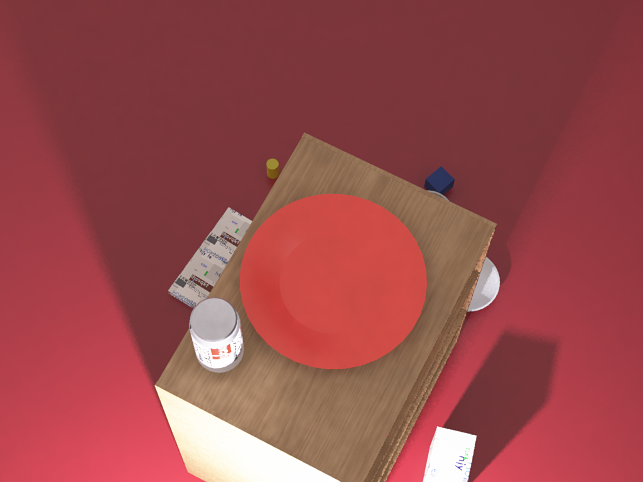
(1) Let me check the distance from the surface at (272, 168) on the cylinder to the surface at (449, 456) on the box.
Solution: Around 61 cm
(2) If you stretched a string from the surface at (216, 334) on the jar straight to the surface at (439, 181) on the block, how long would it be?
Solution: Around 85 cm
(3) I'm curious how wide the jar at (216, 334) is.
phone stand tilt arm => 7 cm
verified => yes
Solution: Around 6 cm
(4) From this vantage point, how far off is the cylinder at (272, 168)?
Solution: Around 236 cm
